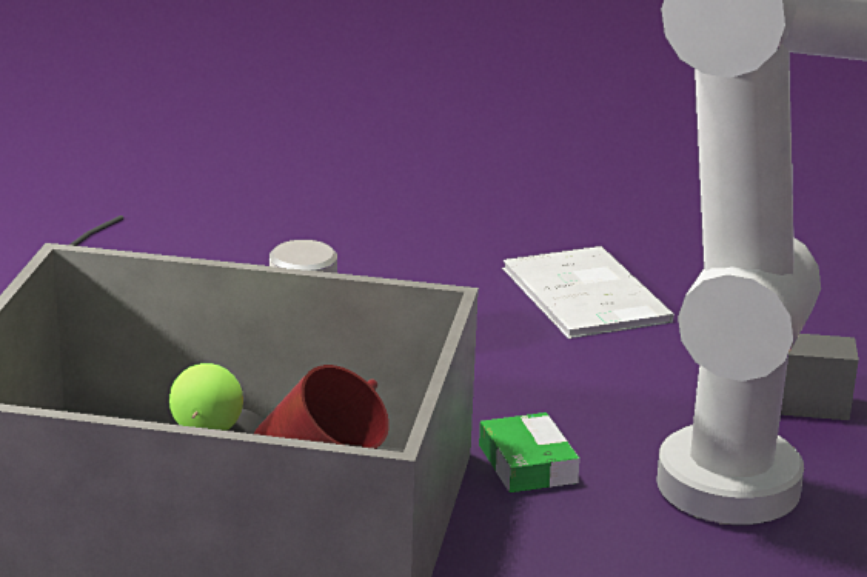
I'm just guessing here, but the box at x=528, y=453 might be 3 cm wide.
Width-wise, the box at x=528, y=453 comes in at 8 cm.
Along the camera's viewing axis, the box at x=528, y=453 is 171 cm out.
